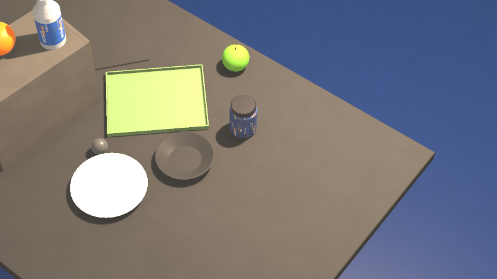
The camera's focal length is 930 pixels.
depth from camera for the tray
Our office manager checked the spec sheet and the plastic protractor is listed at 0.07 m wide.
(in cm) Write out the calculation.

Real size ≈ 25.2 cm
Opposite edges: (106, 104), (205, 96)
Apparent size = √((205 − 106)² + (104 − 96)²) = 99 px
Depth = focal length × real size / apparent size = 930 × 25.2 / 99 = 236.7 cm
